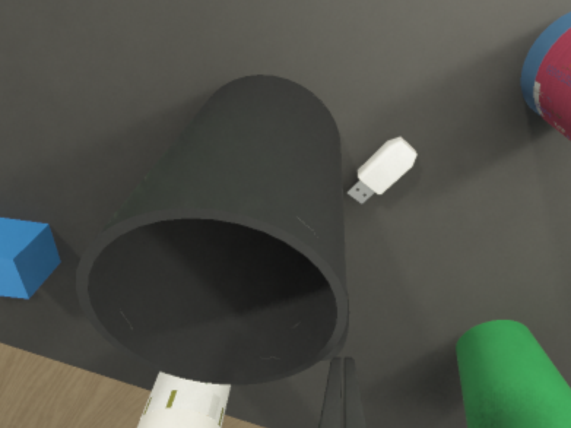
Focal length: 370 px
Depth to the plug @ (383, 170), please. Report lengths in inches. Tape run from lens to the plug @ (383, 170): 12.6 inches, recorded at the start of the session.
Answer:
The camera is separated from the plug @ (383, 170) by 12.6 inches.
